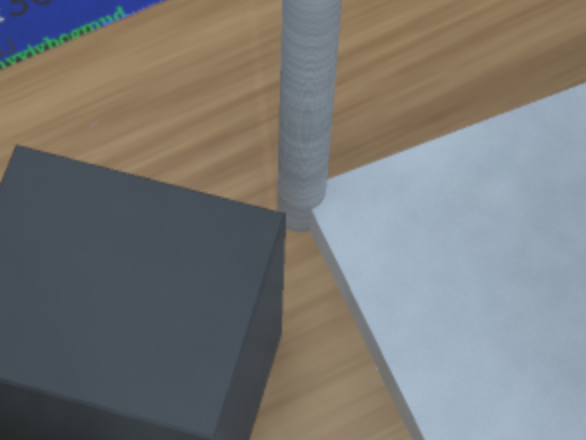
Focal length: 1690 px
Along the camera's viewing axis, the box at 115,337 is 42.5 centimetres out.
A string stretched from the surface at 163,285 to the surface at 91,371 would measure 2.9 centimetres.
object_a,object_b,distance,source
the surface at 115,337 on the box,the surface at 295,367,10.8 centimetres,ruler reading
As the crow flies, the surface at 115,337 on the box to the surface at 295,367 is 10.8 centimetres.
